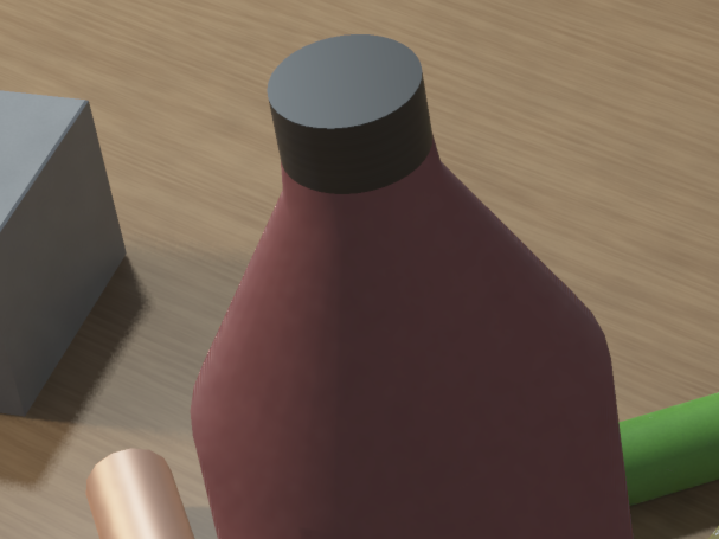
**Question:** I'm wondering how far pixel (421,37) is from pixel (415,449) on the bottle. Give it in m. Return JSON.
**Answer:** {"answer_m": 0.55}

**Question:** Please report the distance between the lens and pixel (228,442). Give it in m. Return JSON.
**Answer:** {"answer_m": 0.64}

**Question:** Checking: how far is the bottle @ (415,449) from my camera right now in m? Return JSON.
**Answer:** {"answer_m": 0.62}

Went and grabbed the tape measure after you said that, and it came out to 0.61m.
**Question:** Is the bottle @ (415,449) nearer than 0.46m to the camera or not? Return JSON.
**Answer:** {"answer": false}

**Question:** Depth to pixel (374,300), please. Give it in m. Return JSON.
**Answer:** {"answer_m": 0.6}

